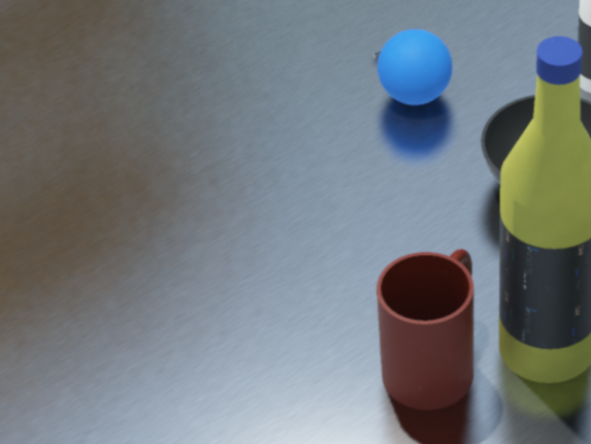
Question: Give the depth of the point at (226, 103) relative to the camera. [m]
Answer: approx. 1.63m

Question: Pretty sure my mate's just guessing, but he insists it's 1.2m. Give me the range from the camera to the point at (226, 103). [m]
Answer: approx. 1.63m

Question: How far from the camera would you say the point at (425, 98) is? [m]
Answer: approx. 1.59m

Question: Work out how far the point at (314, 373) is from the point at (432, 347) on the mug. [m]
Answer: approx. 0.12m

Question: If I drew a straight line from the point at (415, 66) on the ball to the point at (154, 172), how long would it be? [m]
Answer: approx. 0.25m

